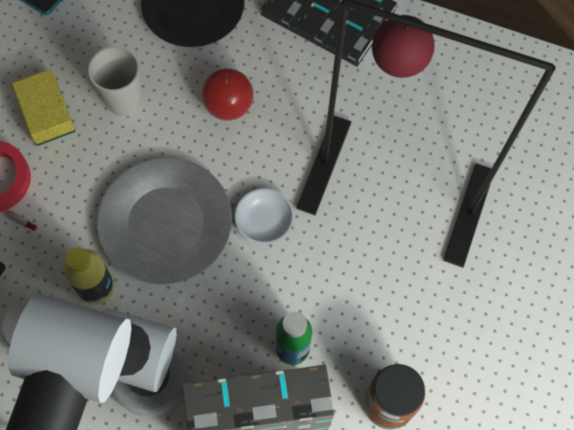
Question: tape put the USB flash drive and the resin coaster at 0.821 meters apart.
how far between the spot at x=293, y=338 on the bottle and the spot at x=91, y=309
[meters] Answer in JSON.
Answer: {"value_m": 0.391}

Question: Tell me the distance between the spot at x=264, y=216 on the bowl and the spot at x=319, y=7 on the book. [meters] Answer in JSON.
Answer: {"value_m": 0.355}

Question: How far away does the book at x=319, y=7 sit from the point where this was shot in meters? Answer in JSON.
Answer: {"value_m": 1.476}

